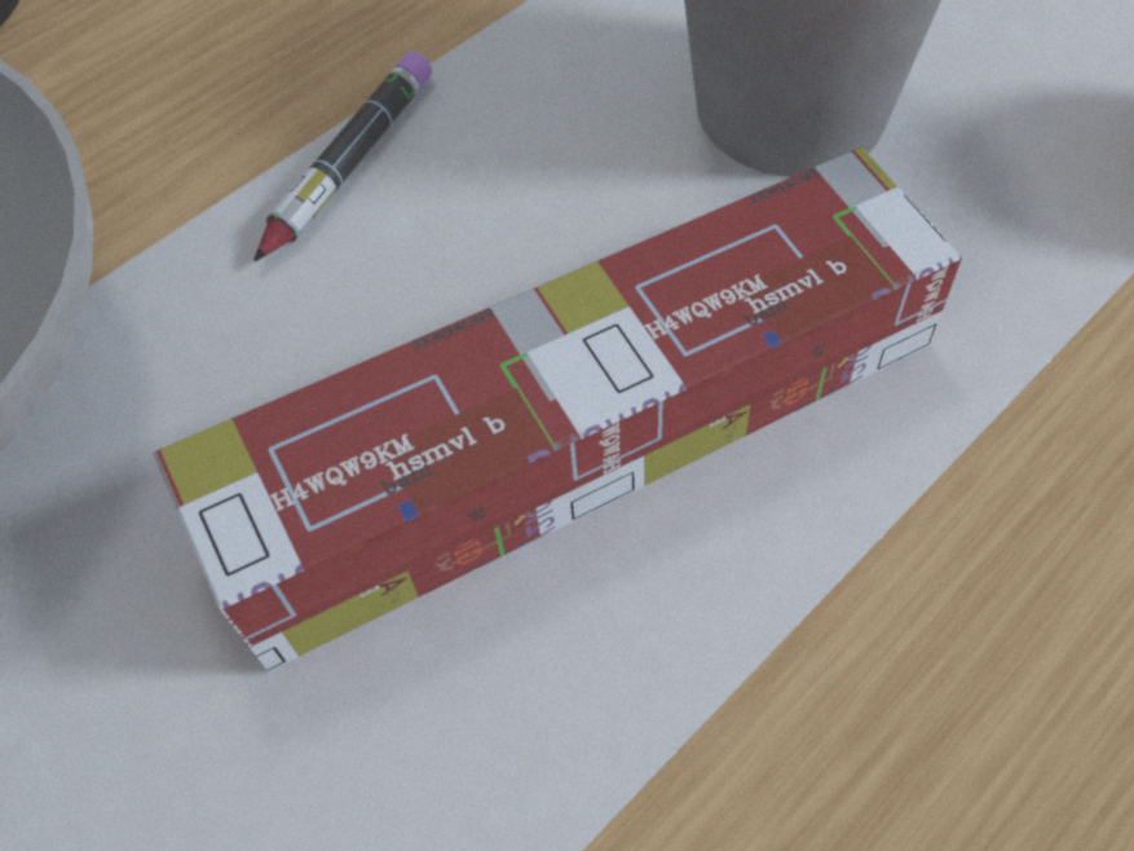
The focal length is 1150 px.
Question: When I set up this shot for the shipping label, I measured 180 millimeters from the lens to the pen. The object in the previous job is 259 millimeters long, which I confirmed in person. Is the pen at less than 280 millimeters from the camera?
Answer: yes

